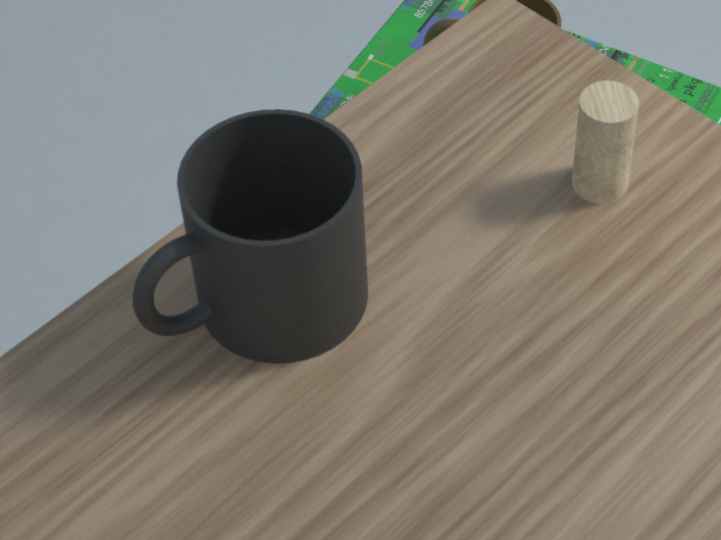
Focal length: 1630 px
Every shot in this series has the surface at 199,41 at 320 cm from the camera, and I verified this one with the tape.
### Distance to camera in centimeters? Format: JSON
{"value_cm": 320}

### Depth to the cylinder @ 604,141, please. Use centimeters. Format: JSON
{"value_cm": 100.6}

